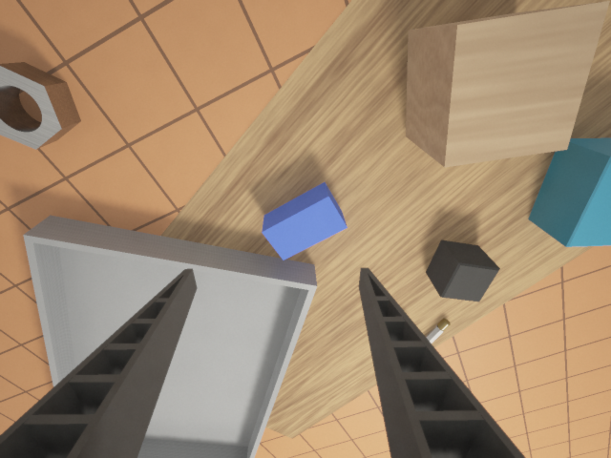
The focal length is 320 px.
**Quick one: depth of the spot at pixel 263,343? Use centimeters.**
30.3 centimeters

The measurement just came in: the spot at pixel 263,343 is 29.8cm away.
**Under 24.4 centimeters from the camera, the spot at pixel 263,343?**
no

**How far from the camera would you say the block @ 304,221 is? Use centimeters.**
21 centimeters

